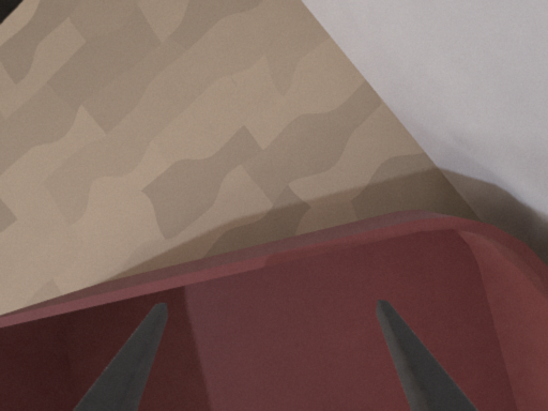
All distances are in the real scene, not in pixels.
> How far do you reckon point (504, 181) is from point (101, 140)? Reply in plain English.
The direct distance between point (504, 181) and point (101, 140) works out to 223 millimeters.
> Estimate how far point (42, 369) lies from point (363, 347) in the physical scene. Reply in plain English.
Going straight from point (363, 347) to point (42, 369) covers 185 millimeters.
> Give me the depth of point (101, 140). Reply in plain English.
Measured from the camera, point (101, 140) is 261 millimeters away.
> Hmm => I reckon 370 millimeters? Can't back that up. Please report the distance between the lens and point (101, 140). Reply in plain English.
Seen from the camera, point (101, 140) lies at a depth of 261 millimeters.
